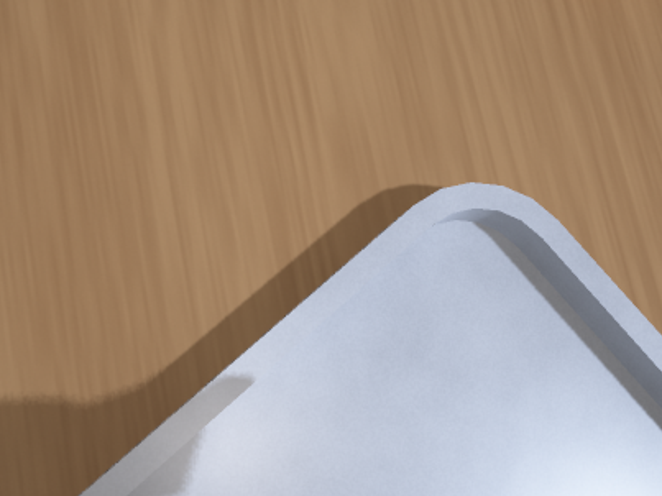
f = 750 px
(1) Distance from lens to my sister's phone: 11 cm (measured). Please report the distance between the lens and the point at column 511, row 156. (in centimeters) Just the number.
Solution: 24.3
